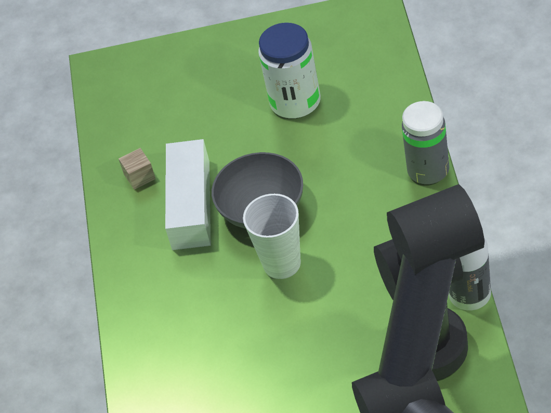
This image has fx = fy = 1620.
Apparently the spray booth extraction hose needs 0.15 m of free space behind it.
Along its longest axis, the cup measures 0.12 m.
